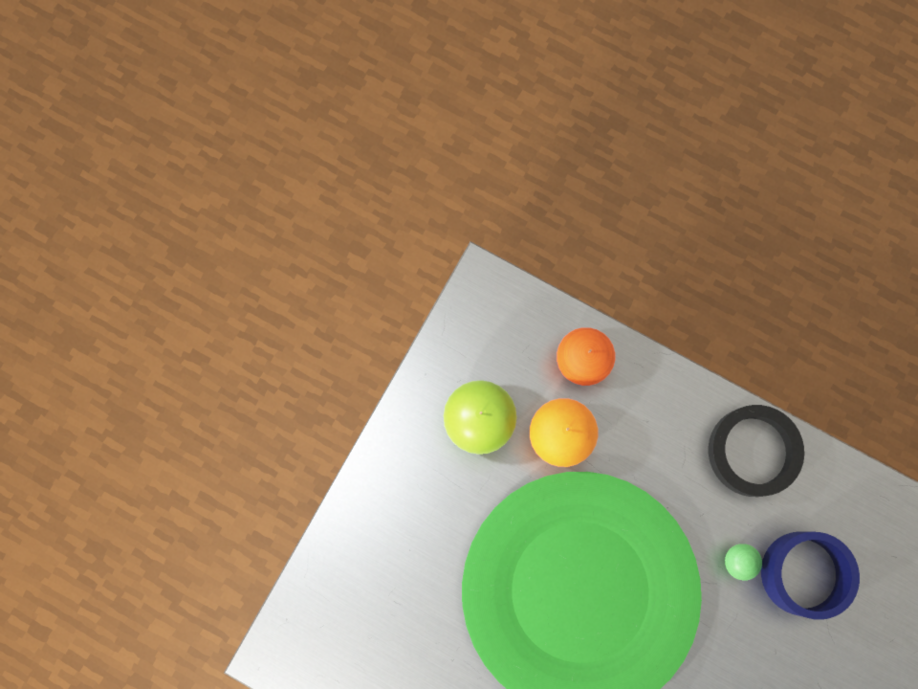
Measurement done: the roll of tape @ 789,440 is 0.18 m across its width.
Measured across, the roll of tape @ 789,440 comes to 0.18 m.
